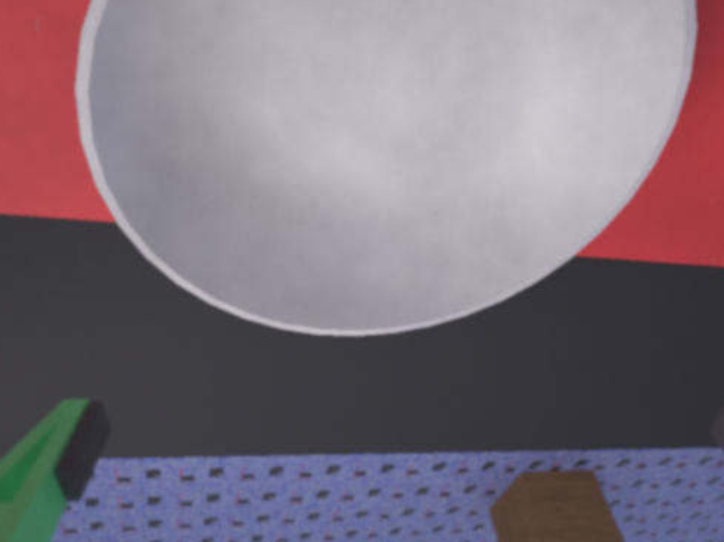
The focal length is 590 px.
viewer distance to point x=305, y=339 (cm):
31.5
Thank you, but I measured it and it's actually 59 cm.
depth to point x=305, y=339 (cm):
59
